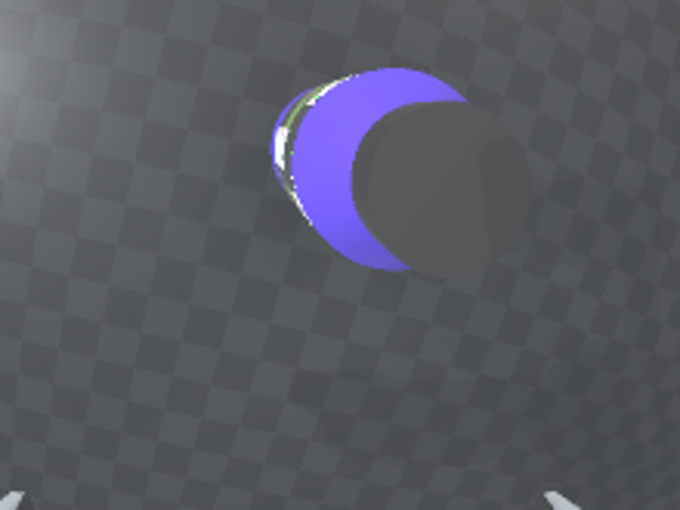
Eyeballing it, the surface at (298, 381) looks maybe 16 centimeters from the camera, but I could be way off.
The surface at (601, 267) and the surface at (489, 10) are 11 centimeters apart.
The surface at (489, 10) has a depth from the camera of 19 centimeters.
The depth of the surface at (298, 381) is 21 centimeters.
